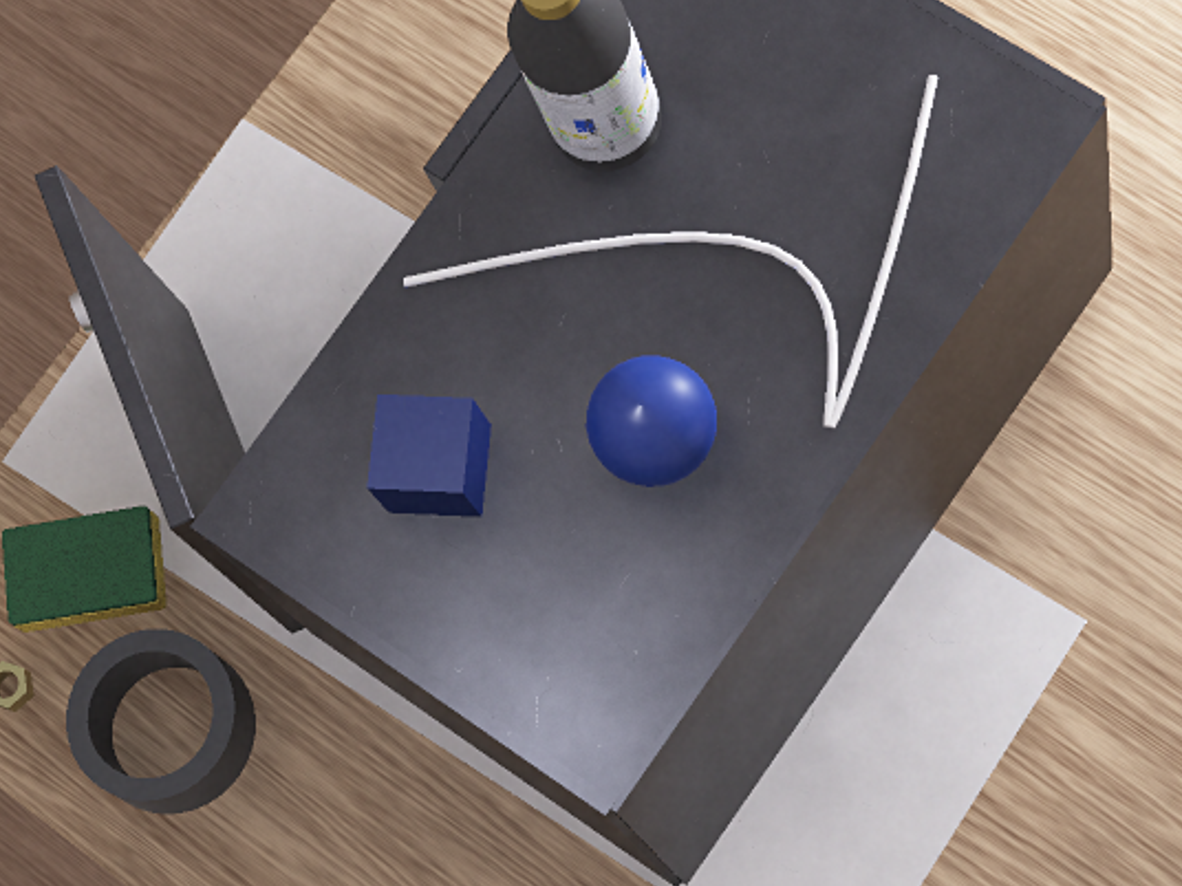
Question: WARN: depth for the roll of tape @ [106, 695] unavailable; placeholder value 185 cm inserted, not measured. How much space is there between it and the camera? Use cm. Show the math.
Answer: Actual size ≈ 11.2 cm
Edge pixels: (82, 669), (239, 774)
Size in the image = √((239 - 82)² + (774 - 669)²) = 189 px
Focal length ≈ 3260 px
Distance = focal length × actual size / size in the image = 3260 × 11.2 / 189 = 193.2 cm
